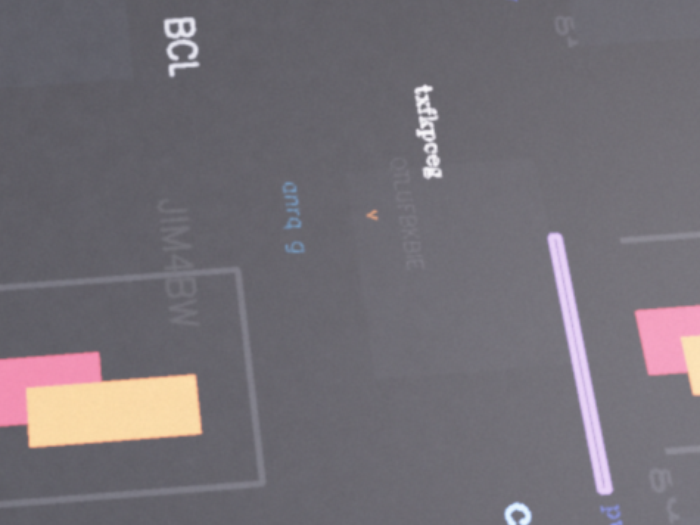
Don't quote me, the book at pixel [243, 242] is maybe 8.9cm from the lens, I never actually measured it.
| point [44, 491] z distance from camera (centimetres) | 25.6 |
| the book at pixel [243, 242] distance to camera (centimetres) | 27.9 |
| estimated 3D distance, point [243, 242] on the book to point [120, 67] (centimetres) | 4.1 |
